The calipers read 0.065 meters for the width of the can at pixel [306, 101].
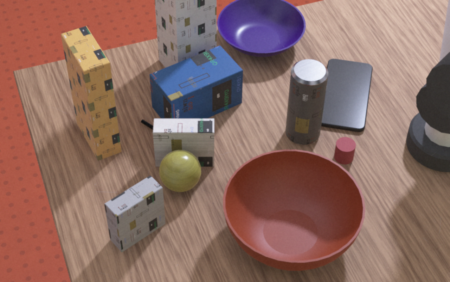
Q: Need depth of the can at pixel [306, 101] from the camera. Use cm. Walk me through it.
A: Real span = 6.5 cm (as stated)
Edge pixels: (288, 99), (324, 104)
Span in the image = √((324 - 288)² + (104 - 99)²) = 36 px
Focal length ≈ 820 px
Distance = focal length · real span / span in the image = 820 · 6.5 / 36 = 148.1 cm
